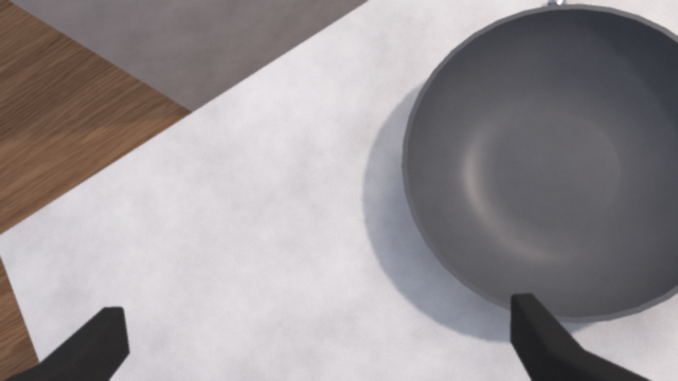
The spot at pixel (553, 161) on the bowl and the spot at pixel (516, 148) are 0.023 m apart.
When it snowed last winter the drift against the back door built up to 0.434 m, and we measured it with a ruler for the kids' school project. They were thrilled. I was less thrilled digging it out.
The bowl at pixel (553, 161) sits 0.354 m from the camera.
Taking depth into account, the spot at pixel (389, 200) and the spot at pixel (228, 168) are 0.114 m apart.
